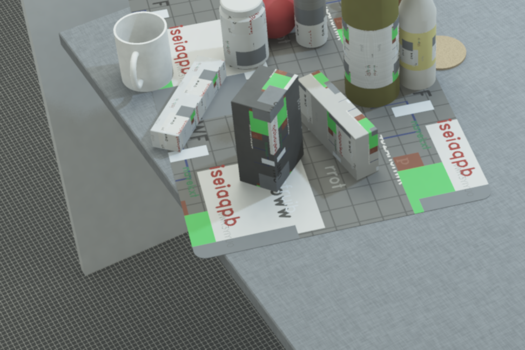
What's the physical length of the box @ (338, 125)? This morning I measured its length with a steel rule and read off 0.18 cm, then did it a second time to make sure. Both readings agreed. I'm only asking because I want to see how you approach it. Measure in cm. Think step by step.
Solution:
0.18 cm can't be right, so I'll go by the picture.
Depth ≈ 223.7 cm
Edge pixels: (299, 82), (378, 167)
Span in the image = sqrt((378 - 299)^2 + (167 - 82)^2) = 116 px
Focal length ≈ 1470 px
True span = depth * span in the image / focal length = 223.7 * 116 / 1470 = 17.7 cm
